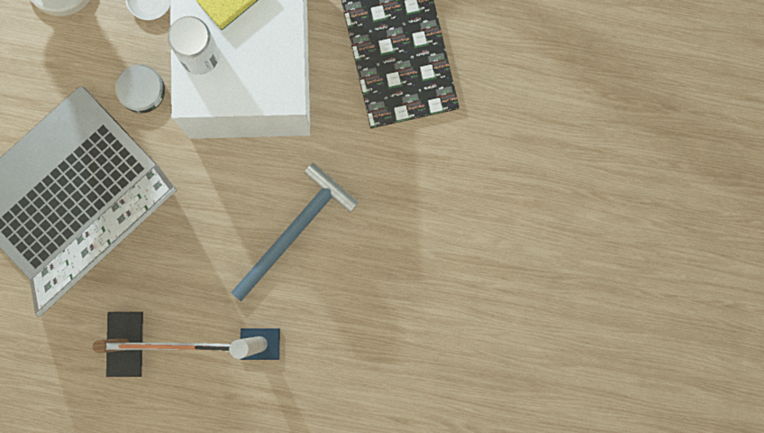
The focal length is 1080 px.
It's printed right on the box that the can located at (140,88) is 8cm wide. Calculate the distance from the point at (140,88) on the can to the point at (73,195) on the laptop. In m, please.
0.2
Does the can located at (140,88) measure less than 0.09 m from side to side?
Yep
